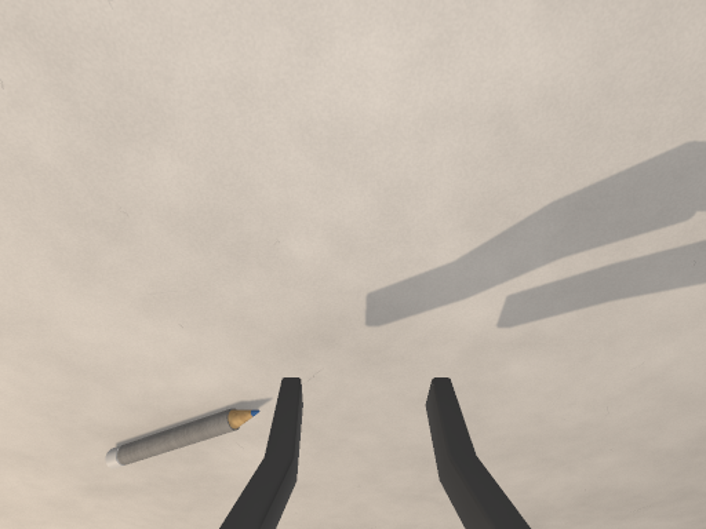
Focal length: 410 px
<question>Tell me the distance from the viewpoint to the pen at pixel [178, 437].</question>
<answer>7.4 inches</answer>
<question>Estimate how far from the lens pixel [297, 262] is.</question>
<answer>5.3 inches</answer>
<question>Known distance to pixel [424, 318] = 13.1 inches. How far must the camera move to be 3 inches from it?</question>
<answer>10.1 inches</answer>
